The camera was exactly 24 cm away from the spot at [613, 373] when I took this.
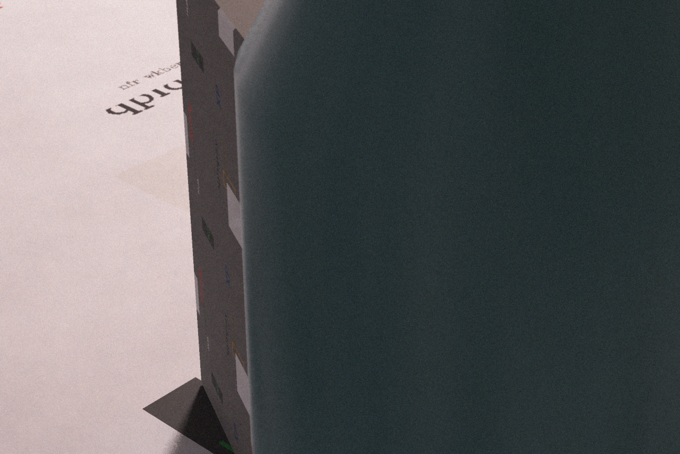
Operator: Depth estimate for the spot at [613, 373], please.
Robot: It's 24 cm, as stated.
